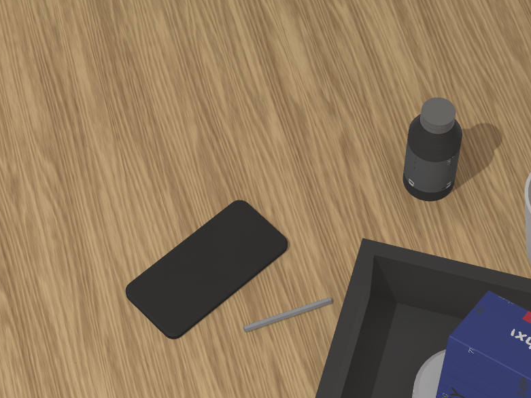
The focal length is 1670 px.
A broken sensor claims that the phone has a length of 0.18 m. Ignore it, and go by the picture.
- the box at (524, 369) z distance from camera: 1.29 m
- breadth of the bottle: 0.05 m
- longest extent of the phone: 0.14 m
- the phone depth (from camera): 1.47 m
